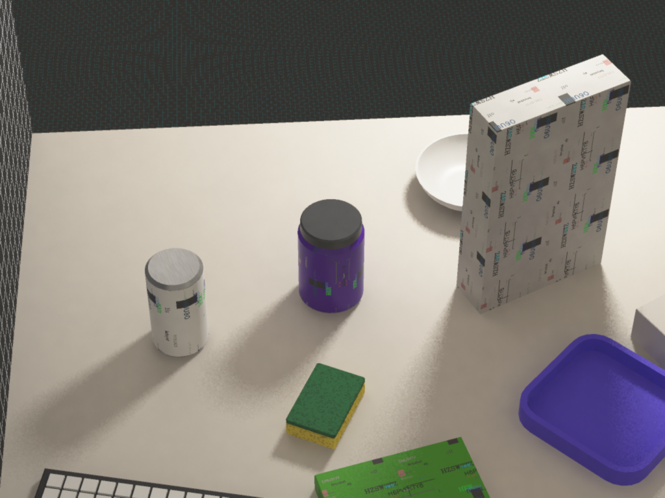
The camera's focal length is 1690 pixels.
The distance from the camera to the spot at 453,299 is 2 m.
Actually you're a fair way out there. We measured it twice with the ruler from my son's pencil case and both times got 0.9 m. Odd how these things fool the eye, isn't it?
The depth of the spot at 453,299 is 0.9 m.
